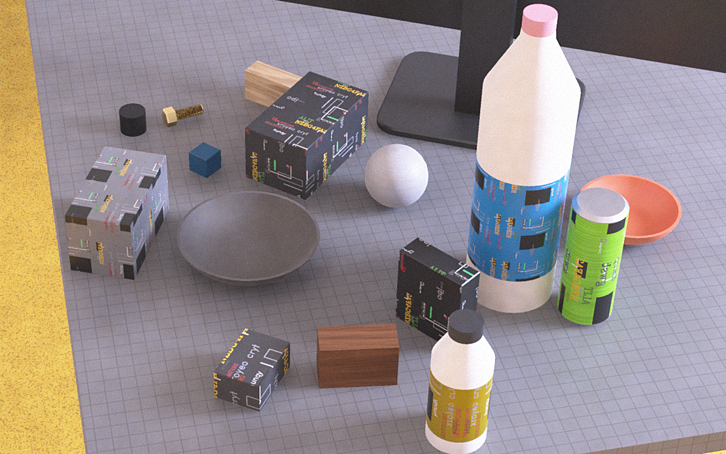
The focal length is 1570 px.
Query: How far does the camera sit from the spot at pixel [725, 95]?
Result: Looks like 1.84m.
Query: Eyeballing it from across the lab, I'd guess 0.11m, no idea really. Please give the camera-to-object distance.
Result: I'd say 1.84m.
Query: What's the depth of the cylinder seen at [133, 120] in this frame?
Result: The depth is 1.73m.
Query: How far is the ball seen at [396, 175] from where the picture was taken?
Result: About 1.61m from the camera.
